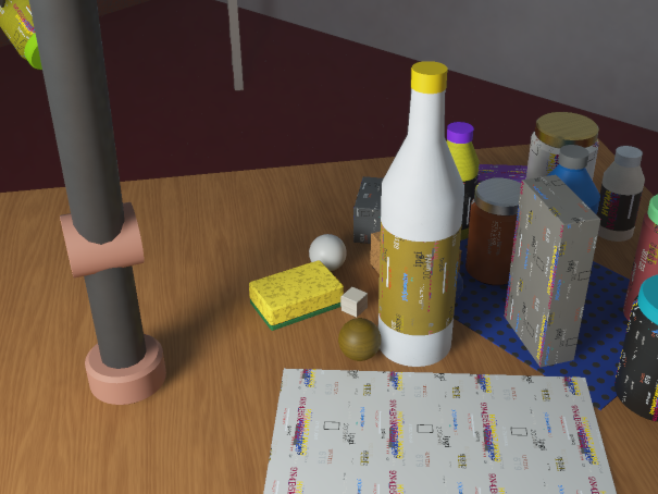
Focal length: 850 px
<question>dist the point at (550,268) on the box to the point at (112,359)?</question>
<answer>41.5 cm</answer>
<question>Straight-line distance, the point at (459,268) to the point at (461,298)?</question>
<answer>3.7 cm</answer>
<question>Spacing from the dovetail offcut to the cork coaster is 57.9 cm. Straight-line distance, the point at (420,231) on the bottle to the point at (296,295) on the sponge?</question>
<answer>19.5 cm</answer>
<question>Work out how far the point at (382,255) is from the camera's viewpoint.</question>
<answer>80.8 cm</answer>
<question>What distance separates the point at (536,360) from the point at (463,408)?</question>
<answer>10.3 cm</answer>
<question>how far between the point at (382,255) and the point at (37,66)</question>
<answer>55.6 cm</answer>
